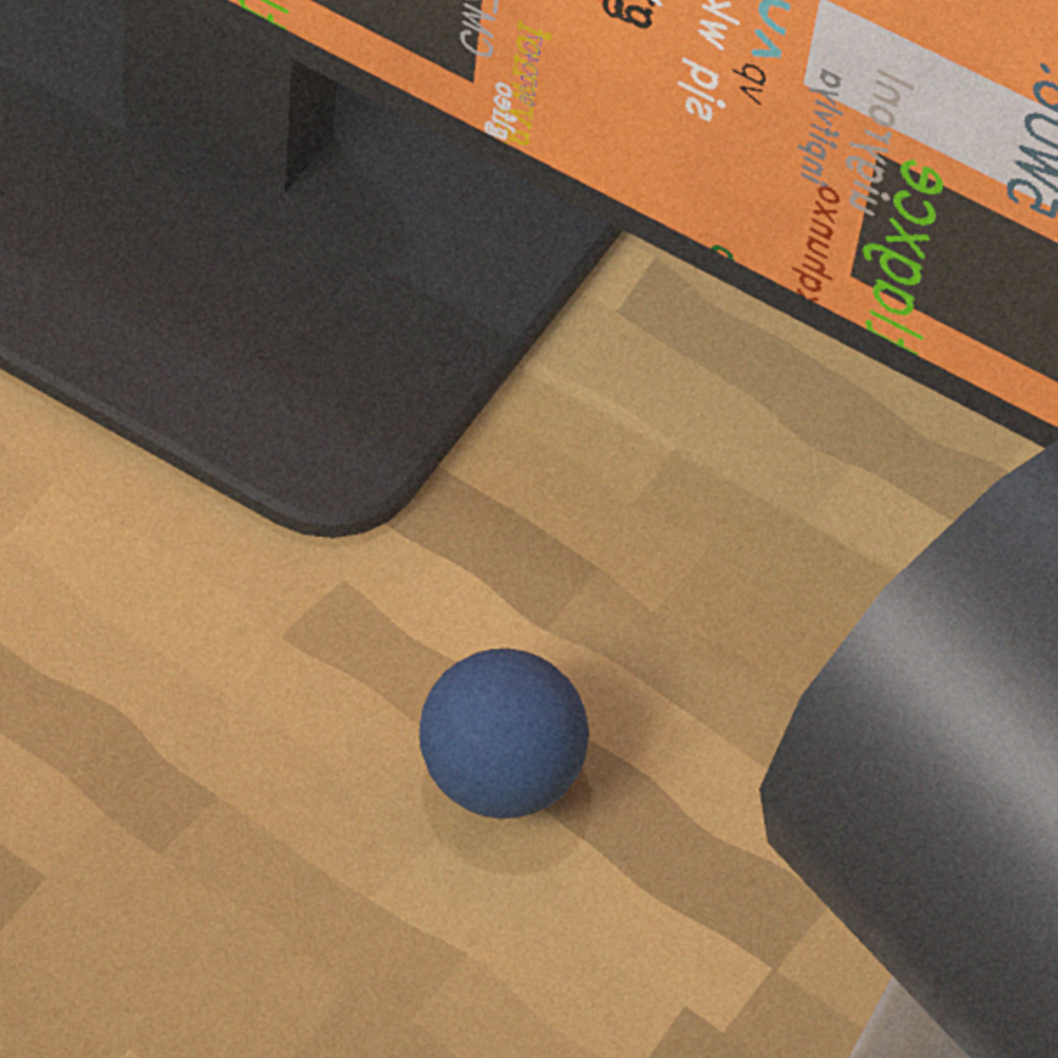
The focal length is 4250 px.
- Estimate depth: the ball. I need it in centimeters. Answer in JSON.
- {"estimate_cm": 105.1}
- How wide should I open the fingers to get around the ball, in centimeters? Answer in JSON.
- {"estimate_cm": 4.2}
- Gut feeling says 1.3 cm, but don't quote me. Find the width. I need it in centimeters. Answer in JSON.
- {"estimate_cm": 4.2}
